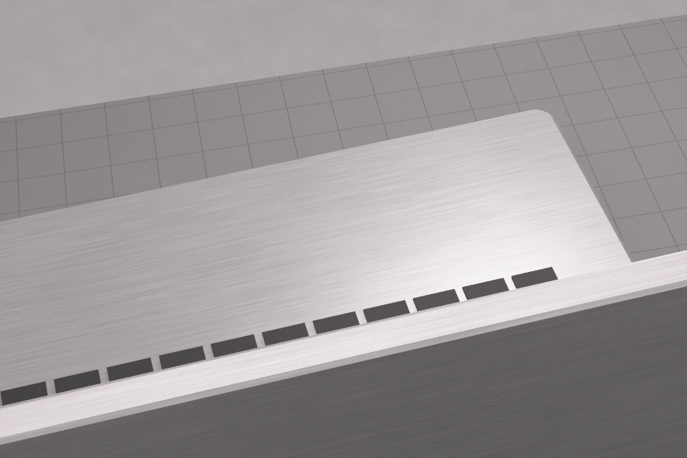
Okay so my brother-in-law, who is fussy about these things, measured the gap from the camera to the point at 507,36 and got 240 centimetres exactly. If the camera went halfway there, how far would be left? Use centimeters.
120 centimetres
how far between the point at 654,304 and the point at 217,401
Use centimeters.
11.9 centimetres
